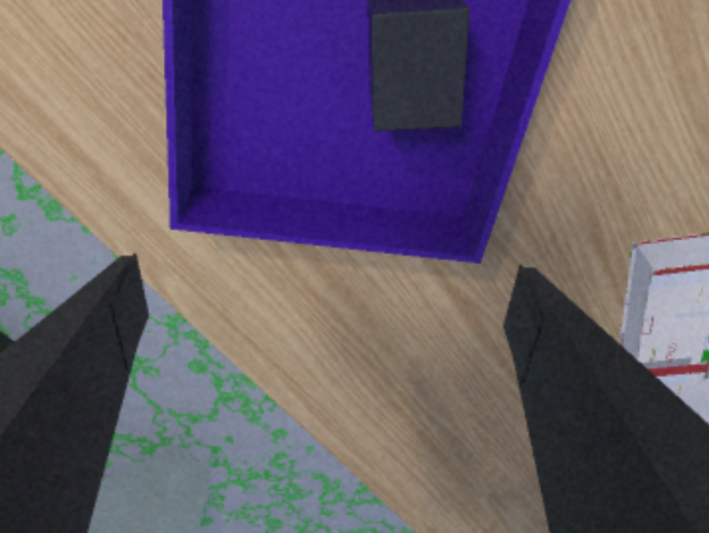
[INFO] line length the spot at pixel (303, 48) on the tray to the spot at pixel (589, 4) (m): 0.13
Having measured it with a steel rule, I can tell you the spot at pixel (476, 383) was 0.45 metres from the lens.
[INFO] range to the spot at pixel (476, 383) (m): 0.45
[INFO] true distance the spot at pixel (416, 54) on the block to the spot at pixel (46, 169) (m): 0.22
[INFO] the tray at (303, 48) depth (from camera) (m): 0.29
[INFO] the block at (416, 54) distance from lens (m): 0.24
